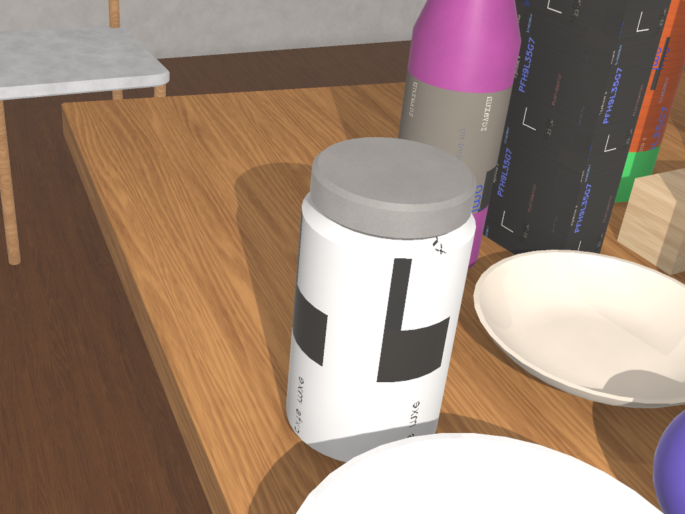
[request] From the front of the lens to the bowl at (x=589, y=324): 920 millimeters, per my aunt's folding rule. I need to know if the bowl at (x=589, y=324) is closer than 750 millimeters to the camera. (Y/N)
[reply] N
